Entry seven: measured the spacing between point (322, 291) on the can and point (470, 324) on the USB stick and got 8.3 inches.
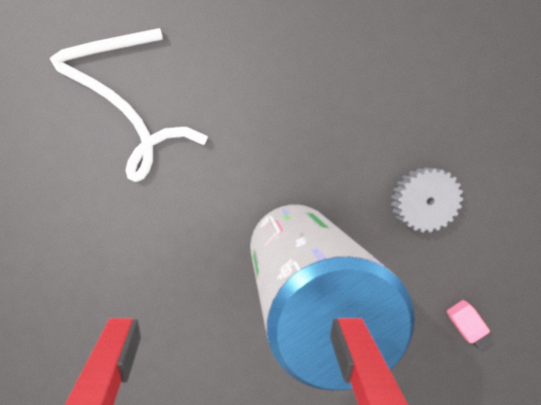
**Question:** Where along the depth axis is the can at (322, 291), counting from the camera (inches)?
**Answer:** 5.6 inches

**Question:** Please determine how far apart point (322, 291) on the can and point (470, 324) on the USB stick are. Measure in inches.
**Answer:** 8.3 inches

